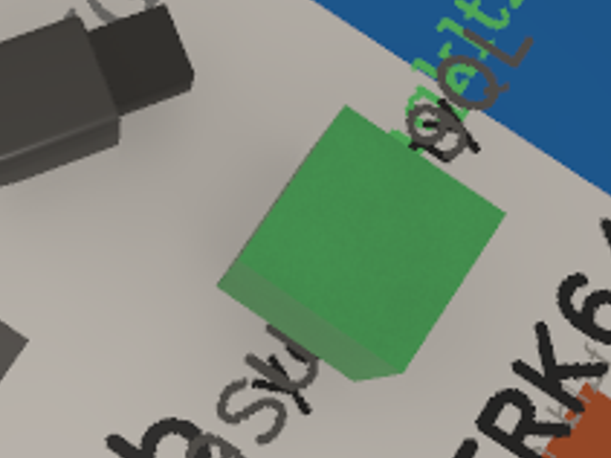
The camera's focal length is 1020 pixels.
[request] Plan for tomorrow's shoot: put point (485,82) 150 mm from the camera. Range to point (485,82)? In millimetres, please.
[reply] In camera coordinates, point (485,82) has a depth of 213 mm.
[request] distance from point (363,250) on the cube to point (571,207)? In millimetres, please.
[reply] The distance from point (363,250) on the cube to point (571,207) is 61 mm.
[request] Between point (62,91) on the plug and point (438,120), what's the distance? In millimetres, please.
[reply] The segment joining point (62,91) on the plug and point (438,120) has a length of 76 mm.
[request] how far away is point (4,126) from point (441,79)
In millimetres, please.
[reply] The vector from point (441,79) to point (4,126) has a length of 88 mm.
